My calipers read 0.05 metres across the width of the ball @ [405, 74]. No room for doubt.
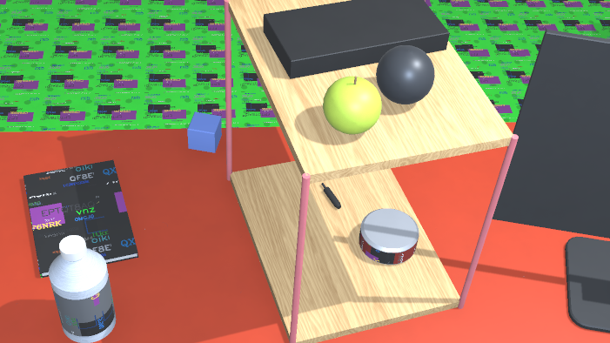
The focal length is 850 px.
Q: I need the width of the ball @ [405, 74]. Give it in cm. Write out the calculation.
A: Physical span = 5.0 cm, as given
No estimate is needed, so the answer is 5.0 cm.
